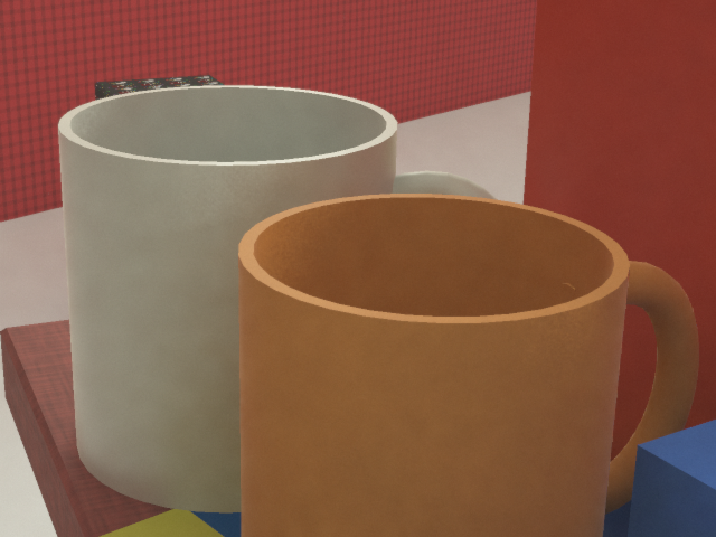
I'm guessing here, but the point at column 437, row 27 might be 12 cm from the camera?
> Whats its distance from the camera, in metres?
3.695
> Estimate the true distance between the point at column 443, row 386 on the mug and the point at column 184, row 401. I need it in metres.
0.117
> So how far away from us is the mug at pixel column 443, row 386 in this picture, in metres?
0.227
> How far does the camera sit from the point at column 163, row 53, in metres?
2.968
